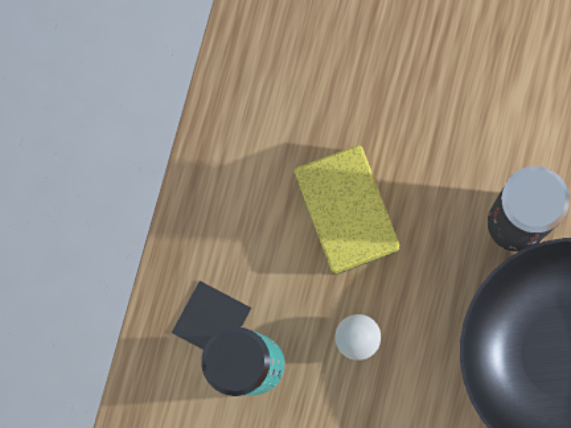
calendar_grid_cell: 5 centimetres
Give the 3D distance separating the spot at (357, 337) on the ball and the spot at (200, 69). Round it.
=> Close to 29 centimetres.
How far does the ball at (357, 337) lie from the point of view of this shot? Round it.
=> Roughly 95 centimetres.
